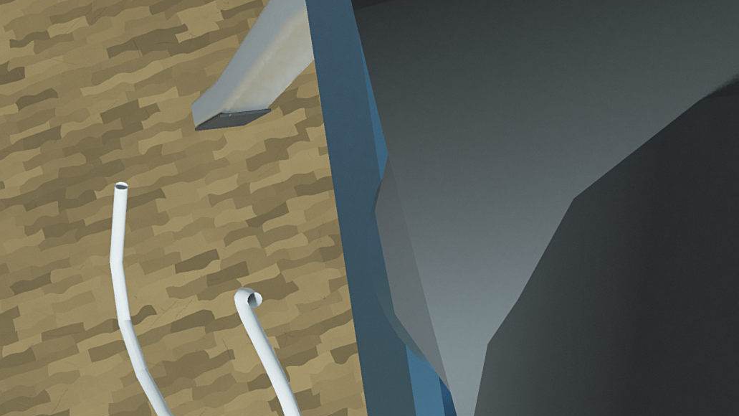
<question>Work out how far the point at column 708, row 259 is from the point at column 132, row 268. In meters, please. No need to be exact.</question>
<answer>1.48 metres</answer>
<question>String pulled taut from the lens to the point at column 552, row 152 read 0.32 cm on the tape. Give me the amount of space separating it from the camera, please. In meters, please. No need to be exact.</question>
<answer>I think there's been a mix-up: it looks like 0.32 metres, not 0.32 cm.</answer>
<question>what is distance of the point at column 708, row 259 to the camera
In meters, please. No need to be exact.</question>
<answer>0.3 metres</answer>
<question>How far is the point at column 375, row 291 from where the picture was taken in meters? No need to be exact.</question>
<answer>0.48 metres</answer>
